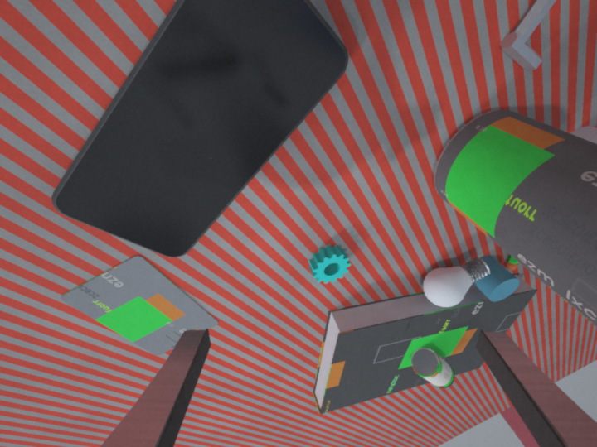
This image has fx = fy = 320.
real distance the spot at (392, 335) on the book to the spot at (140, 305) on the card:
0.202 metres
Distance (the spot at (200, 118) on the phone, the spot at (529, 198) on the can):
0.155 metres
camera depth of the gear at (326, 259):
0.214 metres
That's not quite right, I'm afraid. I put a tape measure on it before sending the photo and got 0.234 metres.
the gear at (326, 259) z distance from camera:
0.234 metres
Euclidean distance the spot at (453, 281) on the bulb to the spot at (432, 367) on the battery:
0.103 metres
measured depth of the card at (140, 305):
0.224 metres
